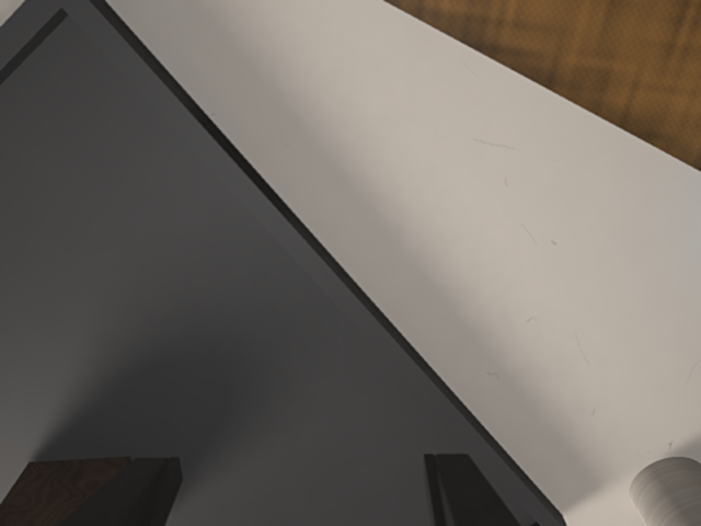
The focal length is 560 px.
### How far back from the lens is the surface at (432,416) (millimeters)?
228 millimeters

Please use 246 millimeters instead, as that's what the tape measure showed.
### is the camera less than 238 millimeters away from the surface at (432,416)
No

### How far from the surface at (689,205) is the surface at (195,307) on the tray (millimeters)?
195 millimeters

